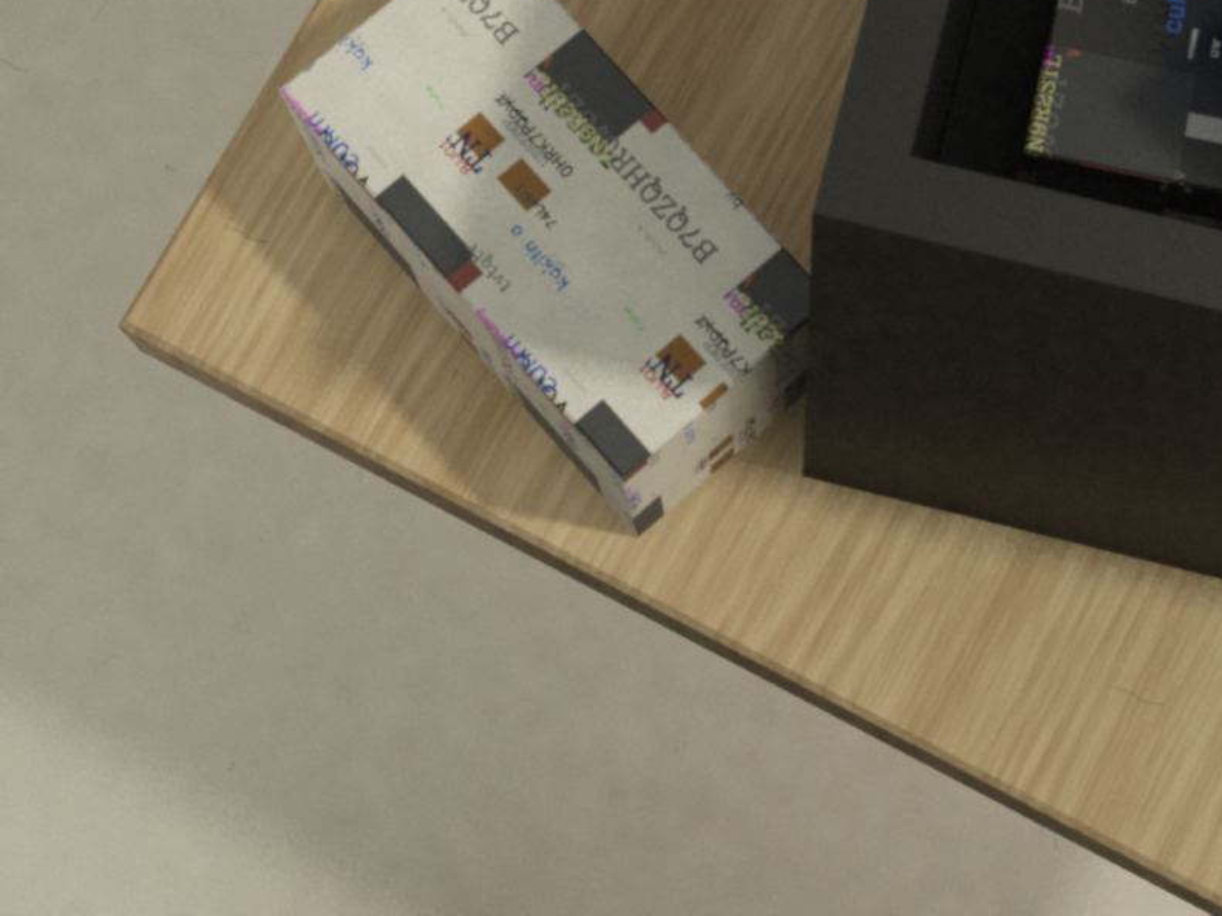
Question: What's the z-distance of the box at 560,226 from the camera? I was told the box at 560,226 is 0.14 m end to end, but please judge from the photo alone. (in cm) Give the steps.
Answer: Physical size ≈ 13.5 cm
Opposite edges: (377, 11), (751, 437)
Size in pixels = √((751 − 377)² + (437 − 11)²) = 567 px
Focal length ≈ 2750 px
Depth = focal length × physical size ÷ size in pixels = 2750 × 13.5 ÷ 567 = 65.5 cm
